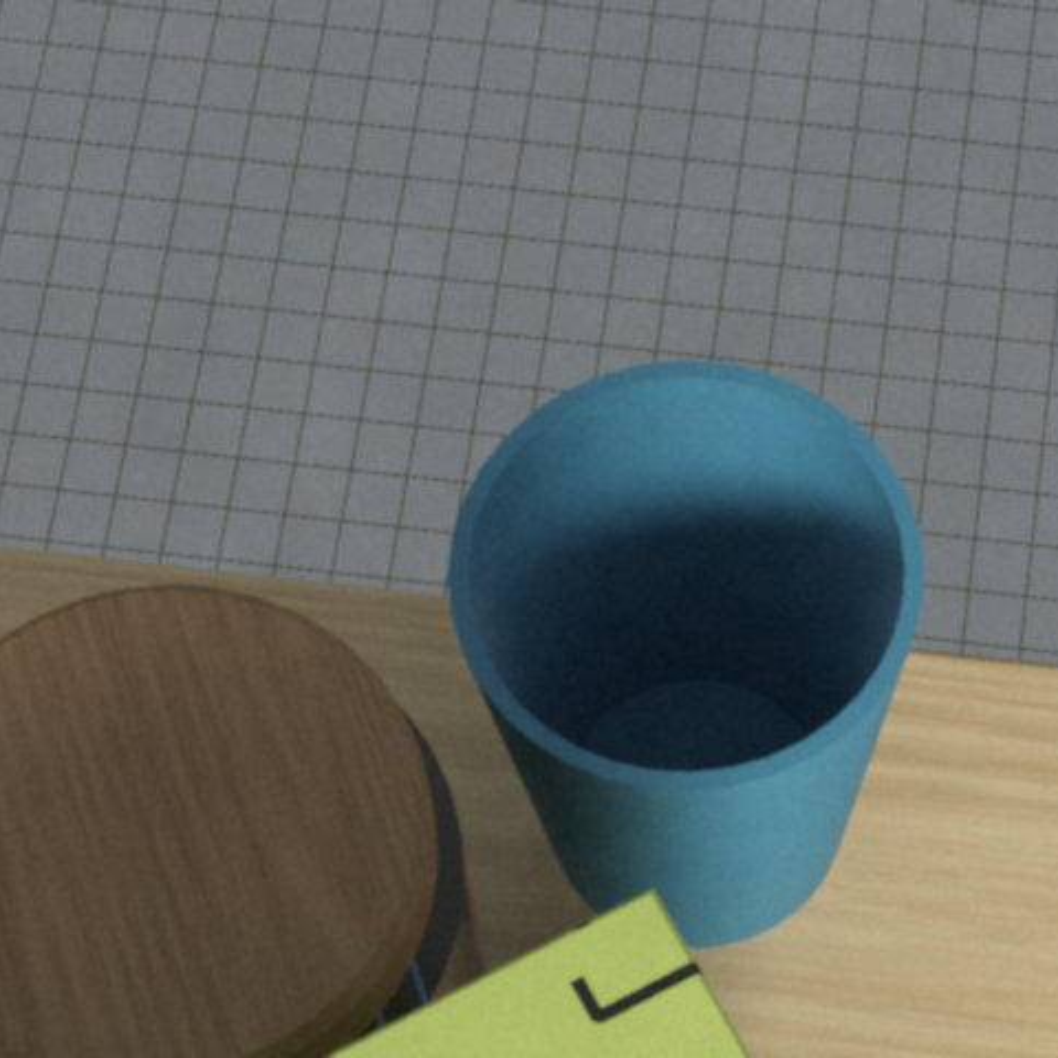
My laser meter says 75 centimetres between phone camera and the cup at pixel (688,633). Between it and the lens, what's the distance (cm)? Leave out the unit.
75

